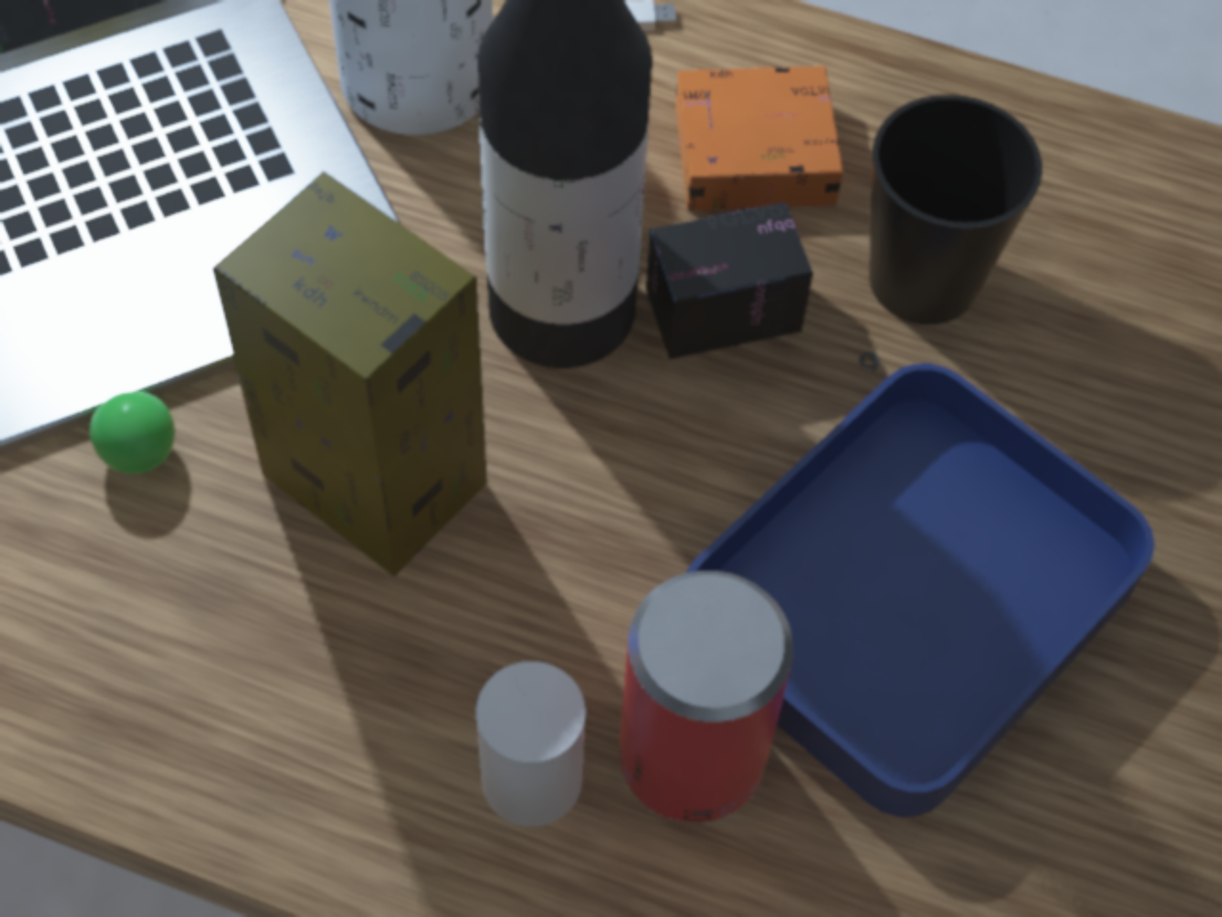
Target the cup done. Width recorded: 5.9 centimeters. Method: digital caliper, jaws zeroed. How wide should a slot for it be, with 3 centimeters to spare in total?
8.9 centimeters
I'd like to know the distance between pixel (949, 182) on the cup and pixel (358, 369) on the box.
29.3 centimeters
